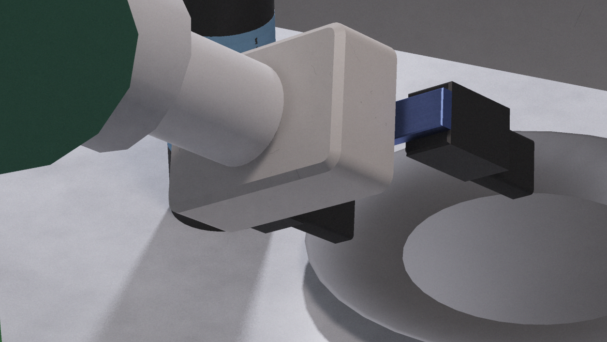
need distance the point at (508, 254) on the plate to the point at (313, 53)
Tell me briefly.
39.3 cm or so.
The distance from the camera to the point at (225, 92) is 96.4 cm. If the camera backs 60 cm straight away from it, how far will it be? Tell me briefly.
That would be 156.4 cm.
